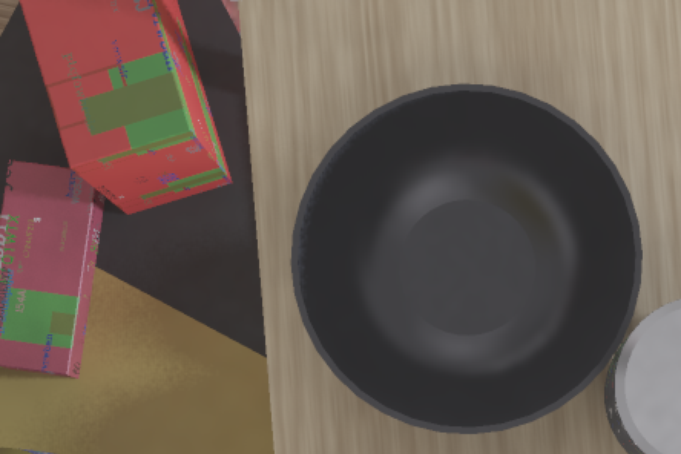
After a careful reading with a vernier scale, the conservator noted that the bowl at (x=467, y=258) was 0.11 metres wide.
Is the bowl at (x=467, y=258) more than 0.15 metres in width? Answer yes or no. no
